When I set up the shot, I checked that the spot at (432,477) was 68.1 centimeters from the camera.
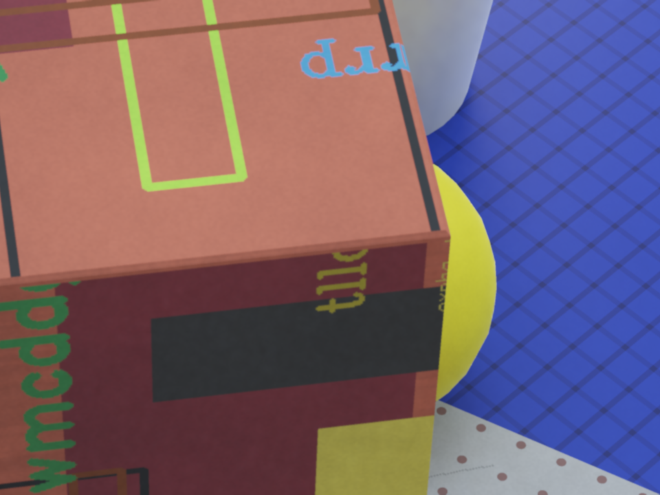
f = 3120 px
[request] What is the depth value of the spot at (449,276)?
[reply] The depth is 65.1 centimeters.
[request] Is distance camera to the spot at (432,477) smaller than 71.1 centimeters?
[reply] yes
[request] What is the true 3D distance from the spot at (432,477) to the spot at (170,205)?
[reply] I get 22.2 centimeters.
